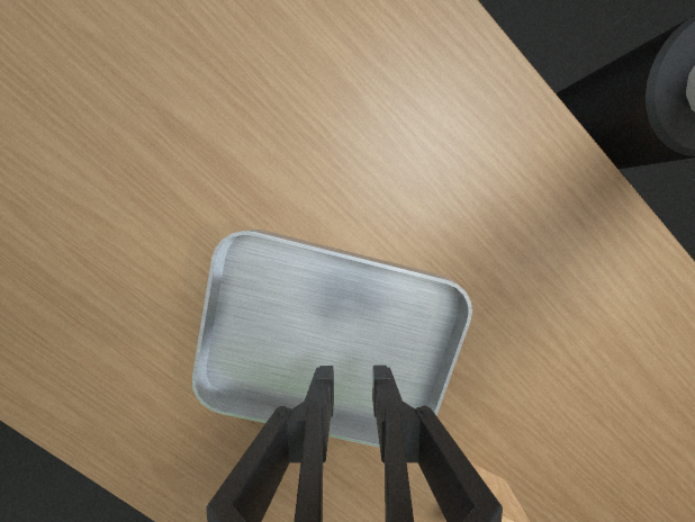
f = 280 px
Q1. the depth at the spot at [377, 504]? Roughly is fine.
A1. 26 cm.

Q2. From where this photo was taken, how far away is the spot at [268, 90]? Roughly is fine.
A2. 20 cm.

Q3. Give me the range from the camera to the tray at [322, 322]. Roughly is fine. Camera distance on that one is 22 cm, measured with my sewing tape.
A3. 22 cm.

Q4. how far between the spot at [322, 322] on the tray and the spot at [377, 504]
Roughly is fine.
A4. 19 cm.

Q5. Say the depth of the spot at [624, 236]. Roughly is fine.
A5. 21 cm.

